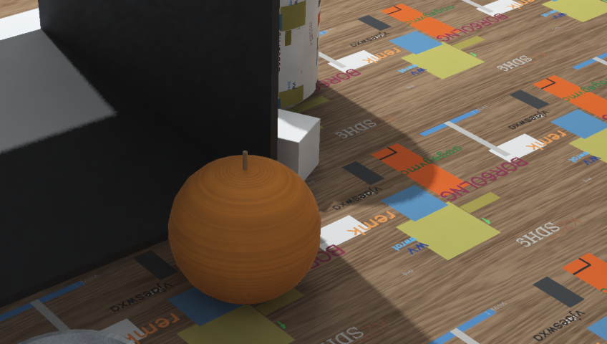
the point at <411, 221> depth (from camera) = 0.748 metres
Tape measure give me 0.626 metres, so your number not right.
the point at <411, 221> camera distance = 0.626 metres
